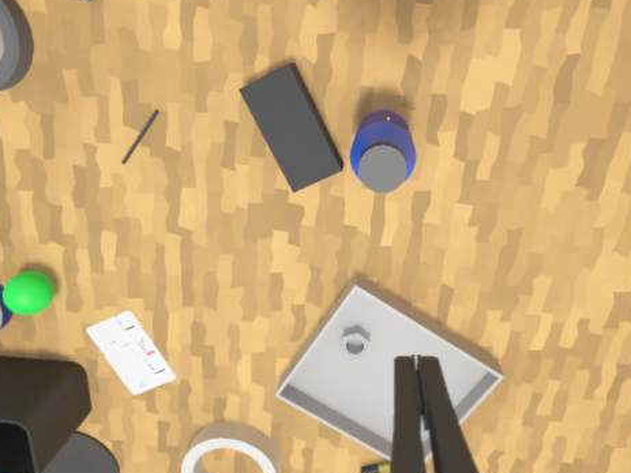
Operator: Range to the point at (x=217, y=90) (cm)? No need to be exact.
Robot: 42 centimeters.
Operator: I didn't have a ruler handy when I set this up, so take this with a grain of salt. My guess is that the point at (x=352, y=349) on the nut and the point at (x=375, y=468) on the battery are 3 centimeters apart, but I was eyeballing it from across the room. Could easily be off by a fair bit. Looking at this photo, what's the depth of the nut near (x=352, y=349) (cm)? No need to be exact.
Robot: 48 centimeters.
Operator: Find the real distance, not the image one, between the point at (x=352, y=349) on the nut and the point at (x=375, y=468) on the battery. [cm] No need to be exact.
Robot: 15 centimeters.
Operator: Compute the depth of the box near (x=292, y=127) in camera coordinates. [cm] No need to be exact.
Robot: 40 centimeters.
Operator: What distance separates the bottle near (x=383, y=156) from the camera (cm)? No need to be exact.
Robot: 30 centimeters.
